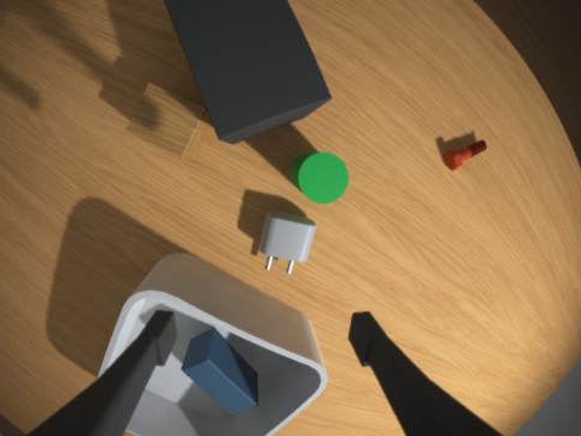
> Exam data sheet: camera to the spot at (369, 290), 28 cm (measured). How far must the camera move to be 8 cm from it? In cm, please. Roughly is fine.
20 cm
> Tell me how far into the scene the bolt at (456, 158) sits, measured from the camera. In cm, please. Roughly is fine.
24 cm
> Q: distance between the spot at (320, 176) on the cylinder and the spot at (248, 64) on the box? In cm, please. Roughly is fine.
9 cm
